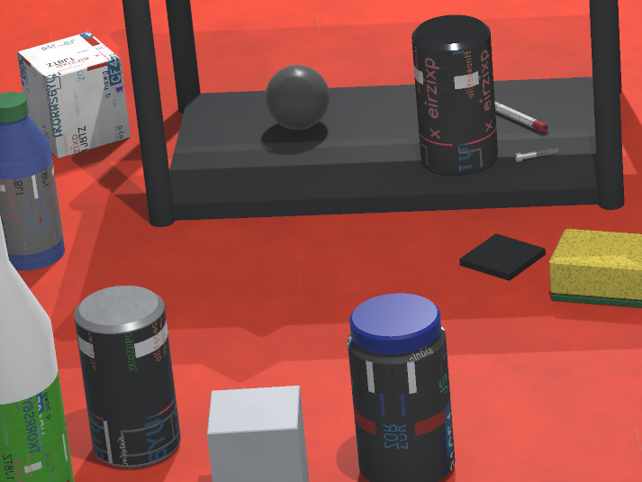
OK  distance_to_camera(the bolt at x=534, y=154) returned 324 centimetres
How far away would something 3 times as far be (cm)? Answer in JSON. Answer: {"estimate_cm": 972}
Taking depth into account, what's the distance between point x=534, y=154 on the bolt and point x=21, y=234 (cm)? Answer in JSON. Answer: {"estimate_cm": 54}
